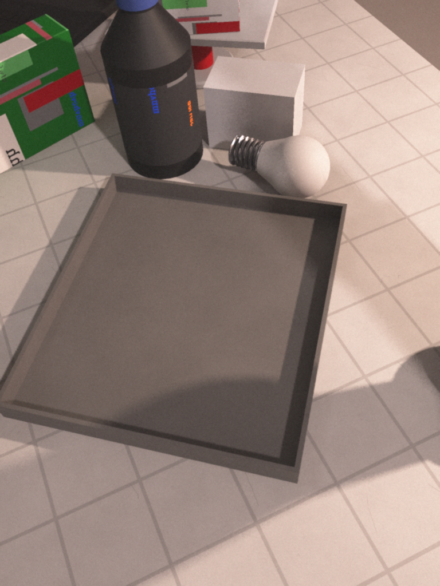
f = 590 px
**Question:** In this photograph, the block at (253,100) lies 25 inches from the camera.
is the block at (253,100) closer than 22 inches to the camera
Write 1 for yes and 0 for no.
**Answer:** 0

